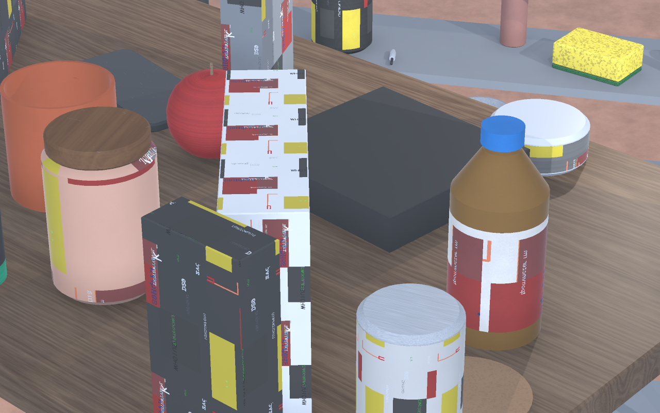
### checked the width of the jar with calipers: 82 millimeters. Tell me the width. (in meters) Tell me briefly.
The jar measures 0.082 m across.

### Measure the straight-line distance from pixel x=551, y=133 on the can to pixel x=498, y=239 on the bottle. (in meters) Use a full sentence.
The direct distance between pixel x=551, y=133 on the can and pixel x=498, y=239 on the bottle works out to 0.284 m.

